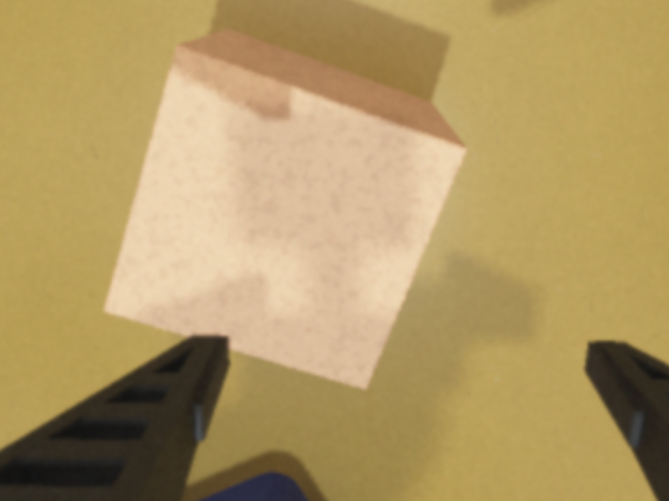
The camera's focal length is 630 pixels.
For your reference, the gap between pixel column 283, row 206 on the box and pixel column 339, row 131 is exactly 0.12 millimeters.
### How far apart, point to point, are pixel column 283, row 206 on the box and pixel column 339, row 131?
Roughly 29 millimeters. The 0.12 millimeters figure must have the wrong number or unit.

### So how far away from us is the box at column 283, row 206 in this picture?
192 millimeters

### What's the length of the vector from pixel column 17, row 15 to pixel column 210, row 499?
247 millimeters

